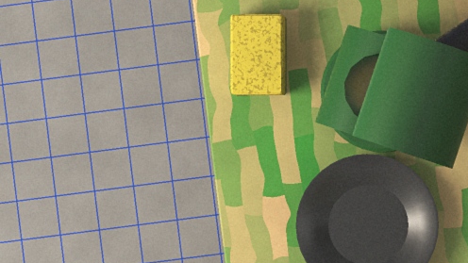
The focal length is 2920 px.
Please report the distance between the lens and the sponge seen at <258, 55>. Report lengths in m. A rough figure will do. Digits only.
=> 3.3
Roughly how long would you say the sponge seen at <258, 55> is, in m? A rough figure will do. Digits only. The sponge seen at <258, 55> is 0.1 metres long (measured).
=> 0.1
